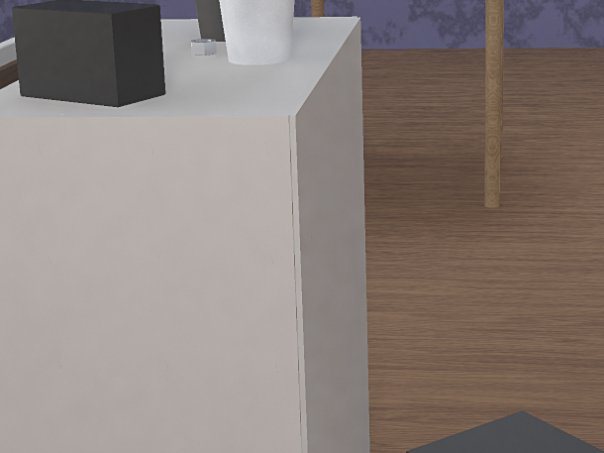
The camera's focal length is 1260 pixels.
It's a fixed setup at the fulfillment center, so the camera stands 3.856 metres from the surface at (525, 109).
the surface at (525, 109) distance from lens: 3.856 metres
